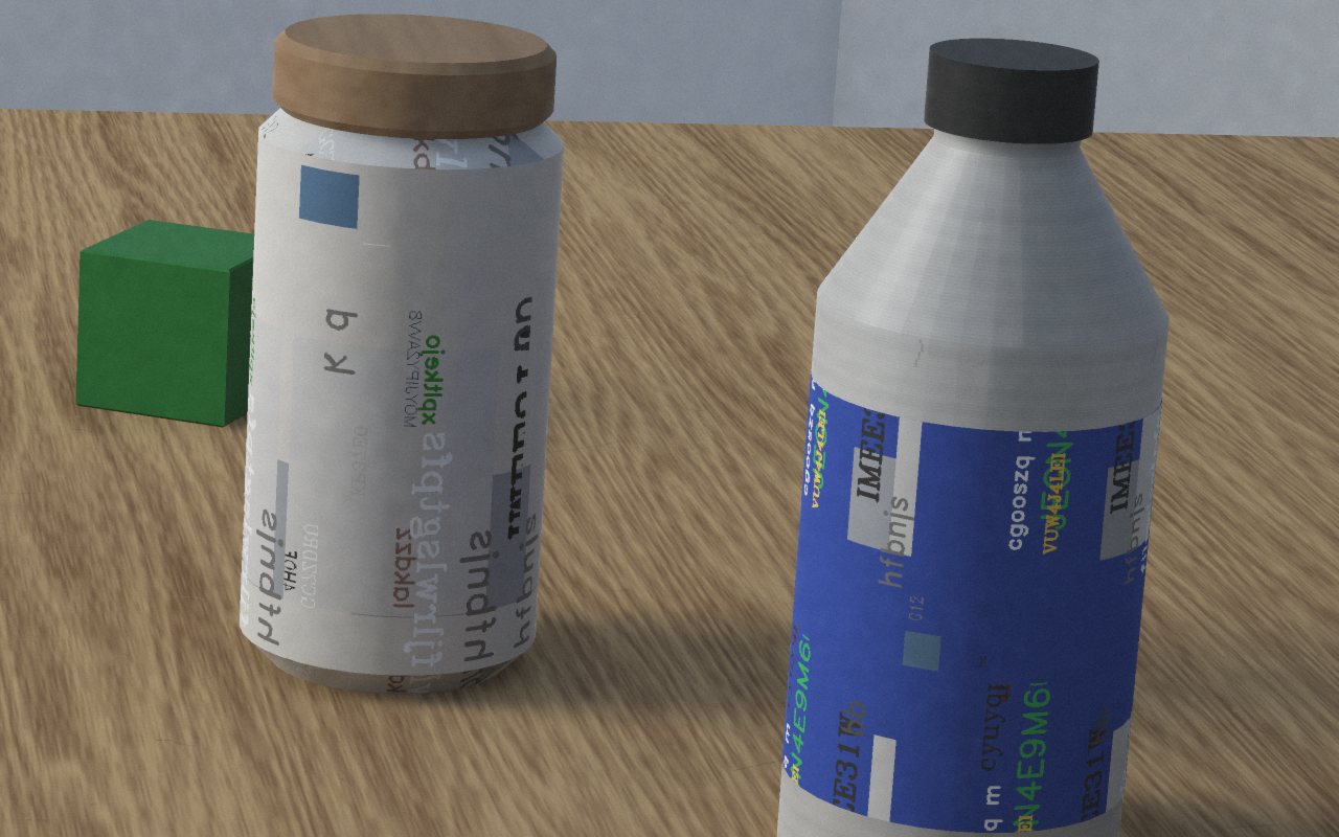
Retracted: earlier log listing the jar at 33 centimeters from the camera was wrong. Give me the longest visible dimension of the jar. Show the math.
Depth ≈ 86.2 cm
Endpoints: (389, 692), (415, 15)
Size in the image = √((415 − 389)² + (692 − 15)²) = 677 px
Focal length ≈ 4290 px
True size = depth × size in the image ÷ focal length = 86.2 × 677 ÷ 4290 = 13.6 cm
